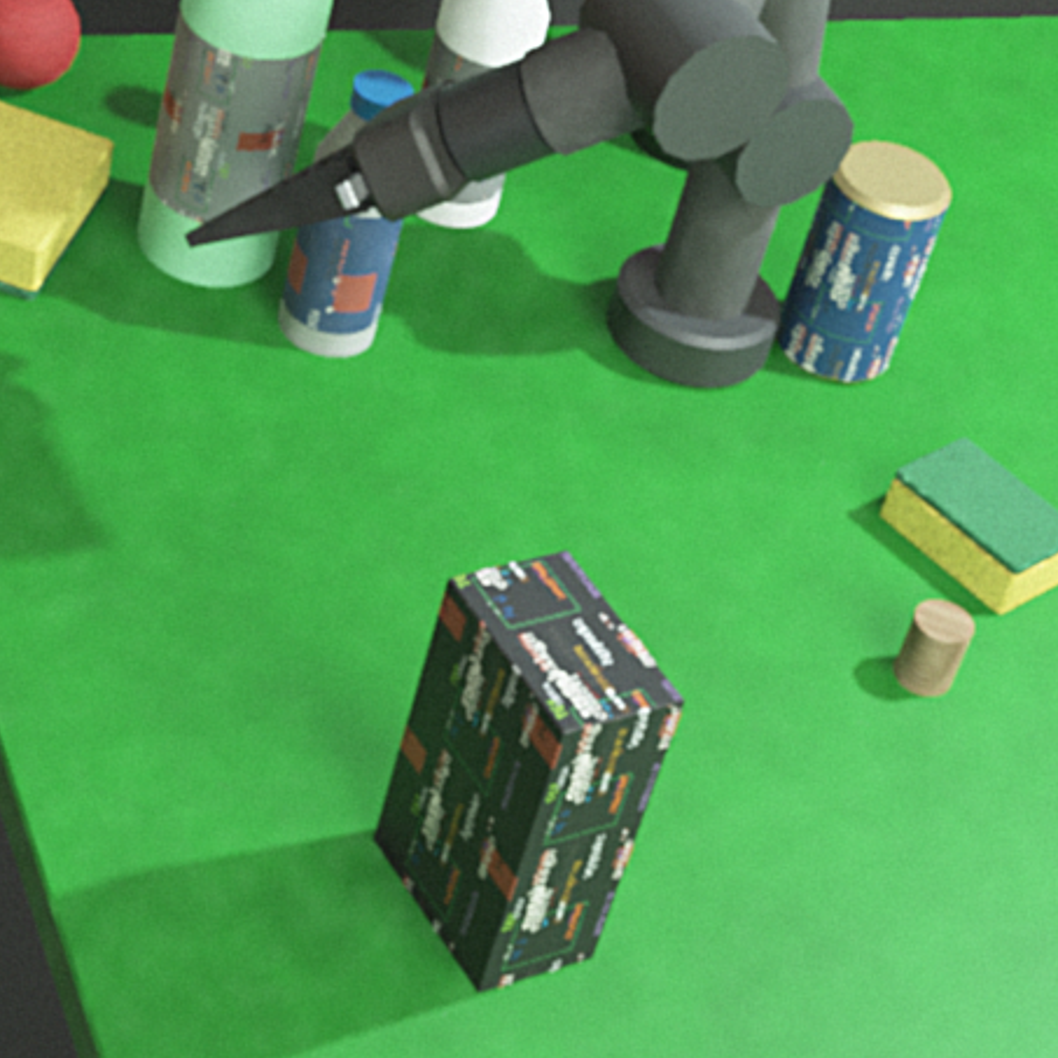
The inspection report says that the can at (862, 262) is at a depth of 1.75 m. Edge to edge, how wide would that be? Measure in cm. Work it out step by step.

Depth = 175.0 cm, as given
Edge pixels: (805, 241), (917, 283)
Span in the image = √((917 − 805)² + (283 − 241)²) = 120 px
Focal length ≈ 3540 px
True span = depth × span in the image ÷ focal length = 175.0 × 120 ÷ 3540 = 5.9 cm
